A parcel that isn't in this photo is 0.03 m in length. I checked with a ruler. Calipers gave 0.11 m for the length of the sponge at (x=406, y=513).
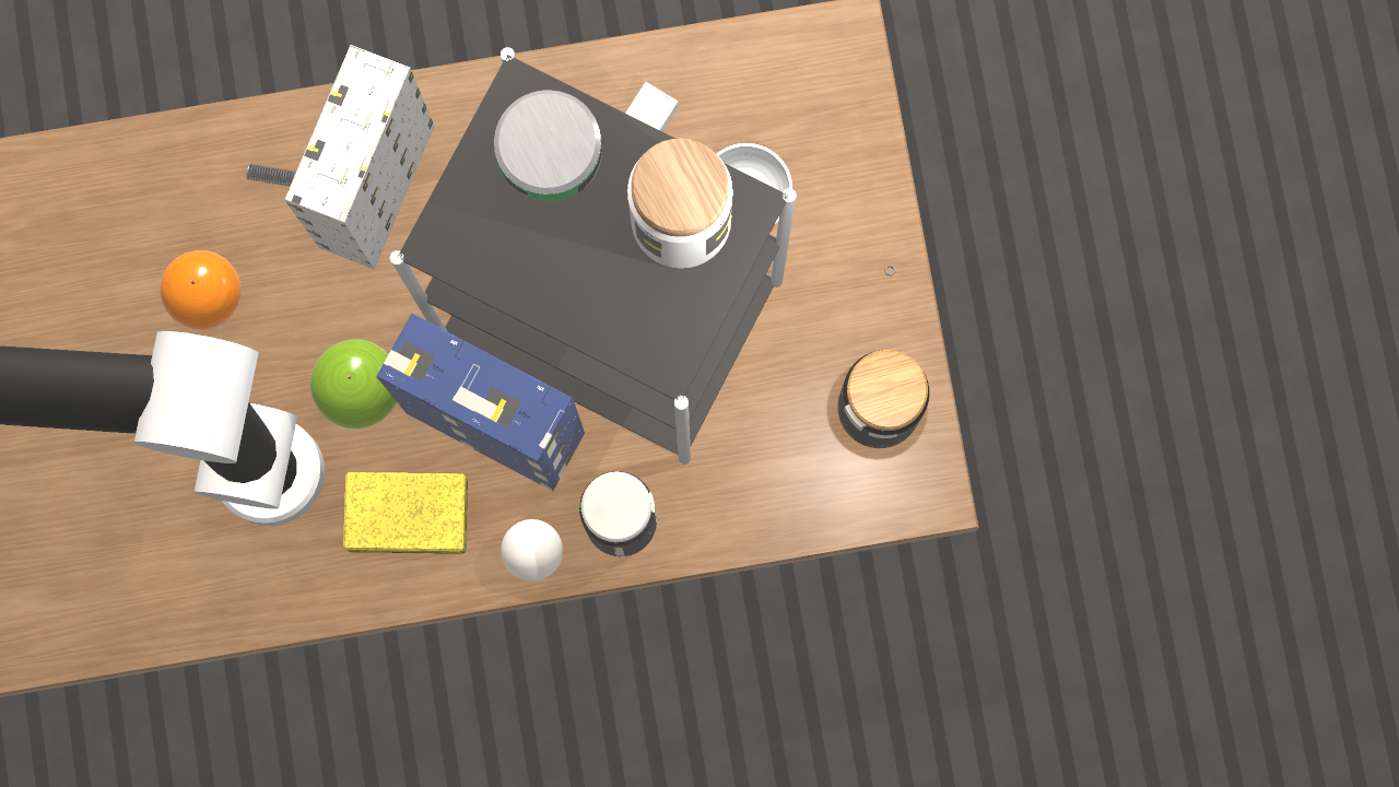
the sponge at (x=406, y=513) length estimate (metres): 0.11
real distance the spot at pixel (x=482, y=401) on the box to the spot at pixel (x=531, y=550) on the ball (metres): 0.2
